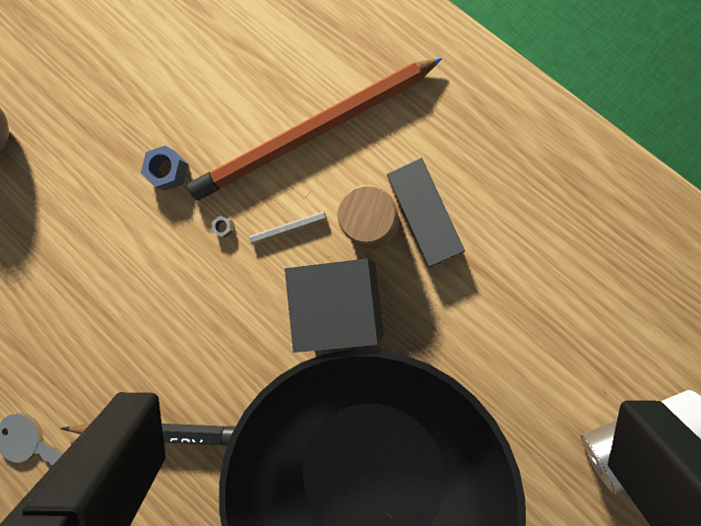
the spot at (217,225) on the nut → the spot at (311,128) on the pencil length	7 cm.
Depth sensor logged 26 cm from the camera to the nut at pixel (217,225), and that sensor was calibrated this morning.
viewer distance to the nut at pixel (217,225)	26 cm.
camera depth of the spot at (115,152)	27.3 cm.
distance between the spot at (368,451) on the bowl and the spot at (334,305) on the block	8.1 cm.
